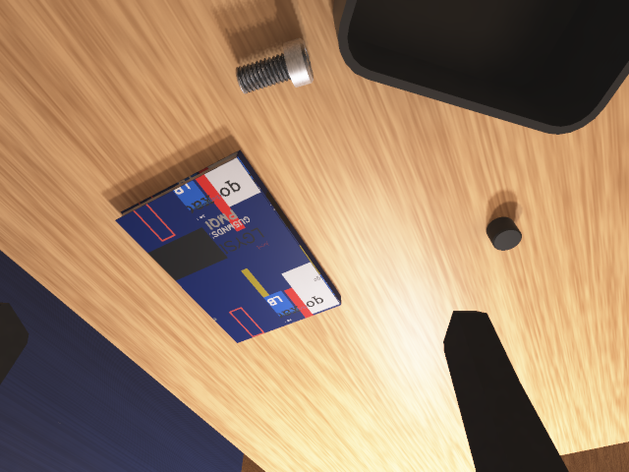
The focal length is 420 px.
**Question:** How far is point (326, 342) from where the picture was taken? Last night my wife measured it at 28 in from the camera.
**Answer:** 28 in

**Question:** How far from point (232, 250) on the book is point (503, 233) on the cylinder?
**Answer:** 14 in

